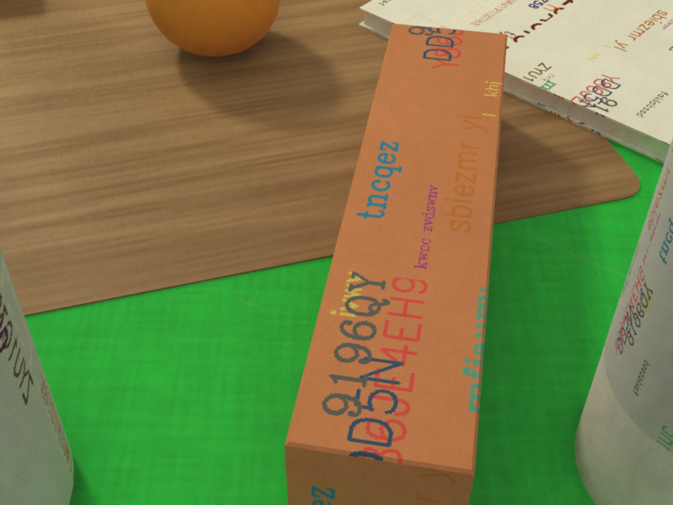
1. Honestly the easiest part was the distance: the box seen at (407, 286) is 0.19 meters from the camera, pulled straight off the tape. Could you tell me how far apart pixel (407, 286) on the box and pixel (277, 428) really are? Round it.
Around 0.04 meters
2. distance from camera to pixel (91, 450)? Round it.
Around 0.2 meters
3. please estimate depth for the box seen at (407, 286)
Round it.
0.19 meters
